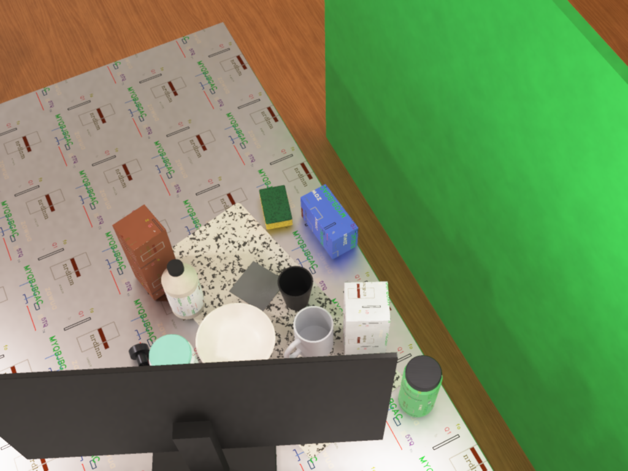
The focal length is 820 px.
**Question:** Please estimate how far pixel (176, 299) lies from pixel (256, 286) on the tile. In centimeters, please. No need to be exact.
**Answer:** About 18 centimeters.

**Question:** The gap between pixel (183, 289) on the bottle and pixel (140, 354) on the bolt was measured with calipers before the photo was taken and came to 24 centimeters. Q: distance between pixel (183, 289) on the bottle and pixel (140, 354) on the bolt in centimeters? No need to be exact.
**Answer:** It's 24 centimeters, as stated.

